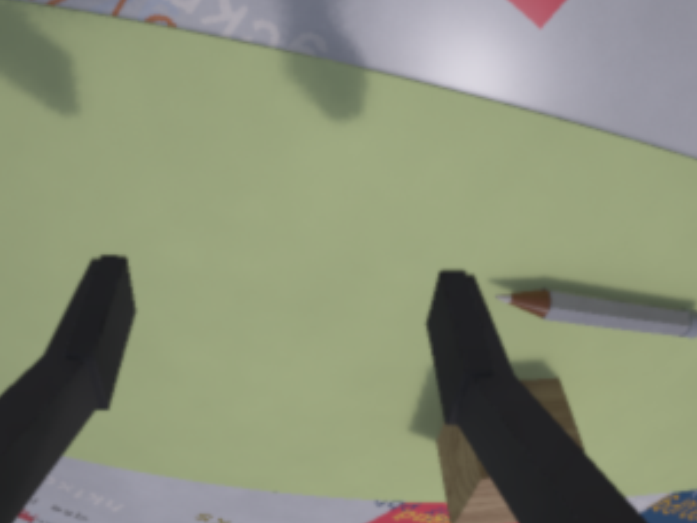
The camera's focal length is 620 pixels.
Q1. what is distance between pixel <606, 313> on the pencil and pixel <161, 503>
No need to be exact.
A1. approx. 23 cm

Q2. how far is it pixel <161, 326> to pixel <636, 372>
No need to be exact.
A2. approx. 19 cm

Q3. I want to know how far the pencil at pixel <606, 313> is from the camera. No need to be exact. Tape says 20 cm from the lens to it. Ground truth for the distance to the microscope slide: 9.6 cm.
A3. 20 cm

